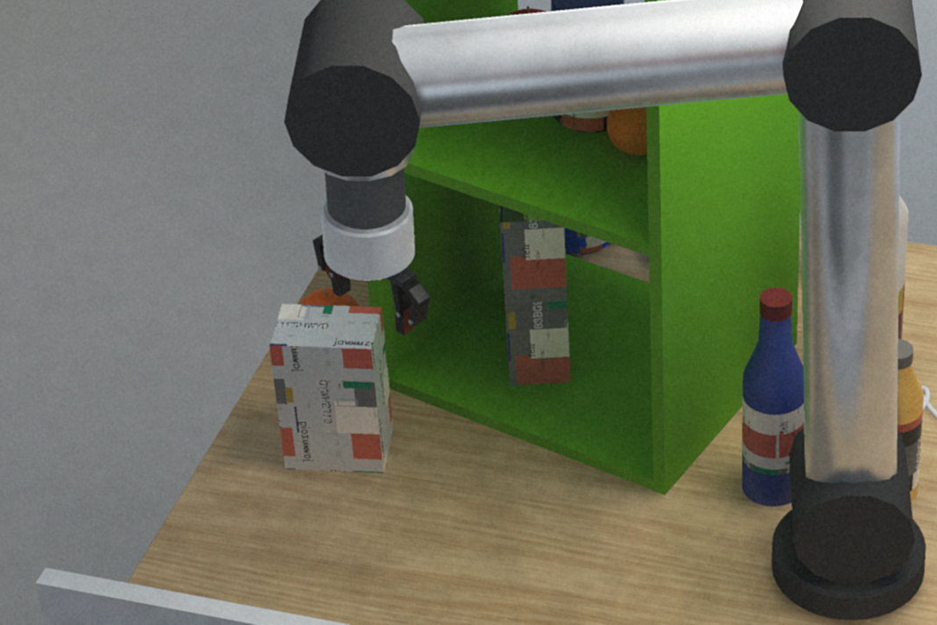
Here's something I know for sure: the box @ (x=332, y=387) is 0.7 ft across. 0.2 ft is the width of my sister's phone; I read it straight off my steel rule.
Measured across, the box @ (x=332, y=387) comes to 0.7 ft.
